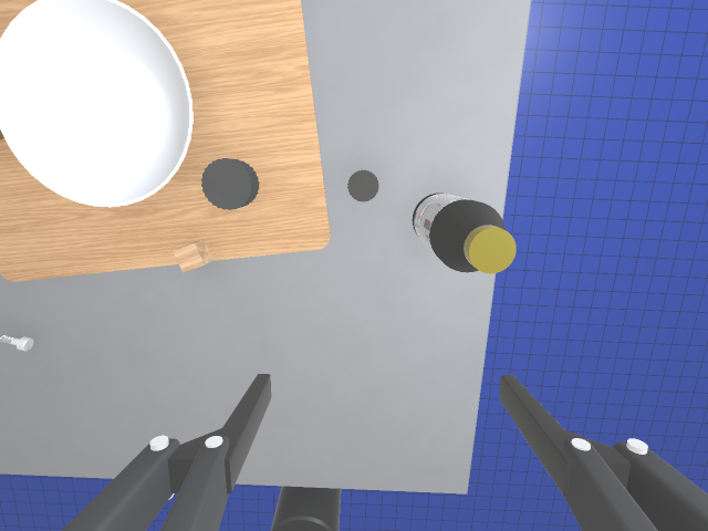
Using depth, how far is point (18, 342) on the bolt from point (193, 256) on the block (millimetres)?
~240 millimetres
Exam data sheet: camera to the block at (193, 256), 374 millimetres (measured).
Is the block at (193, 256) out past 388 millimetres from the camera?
Nope
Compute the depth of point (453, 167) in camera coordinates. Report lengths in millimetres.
~376 millimetres
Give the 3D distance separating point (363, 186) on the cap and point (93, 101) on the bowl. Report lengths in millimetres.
~265 millimetres
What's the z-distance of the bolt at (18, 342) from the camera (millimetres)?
~410 millimetres
